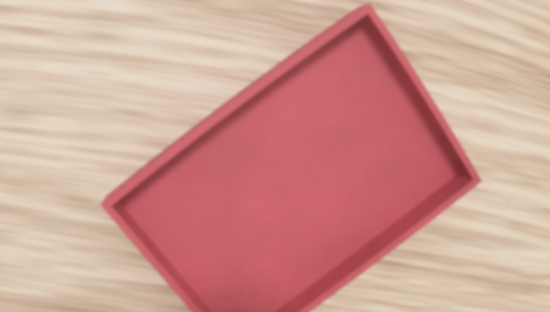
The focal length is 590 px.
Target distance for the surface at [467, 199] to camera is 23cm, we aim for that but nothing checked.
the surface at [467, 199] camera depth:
31.3cm
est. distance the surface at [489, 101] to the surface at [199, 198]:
16.4cm
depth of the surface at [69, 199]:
28.4cm
